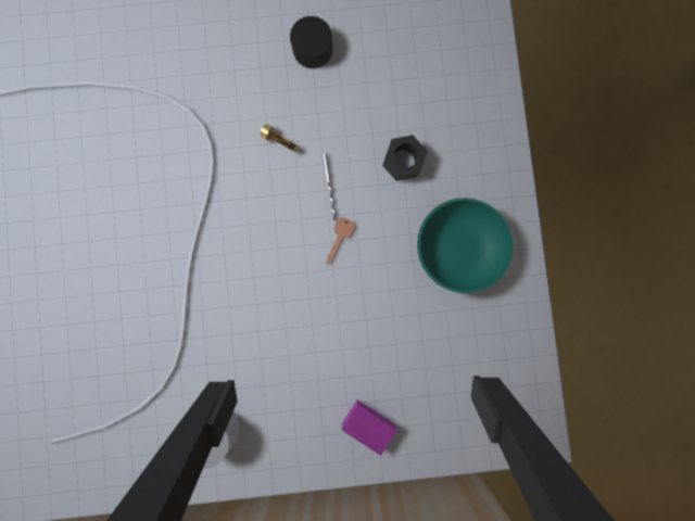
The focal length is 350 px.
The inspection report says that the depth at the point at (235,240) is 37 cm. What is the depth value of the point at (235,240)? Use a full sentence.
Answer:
The point at (235,240) is at a depth of 37 cm.
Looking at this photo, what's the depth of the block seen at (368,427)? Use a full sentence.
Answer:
The camera is separated from the block seen at (368,427) by 34.5 cm.
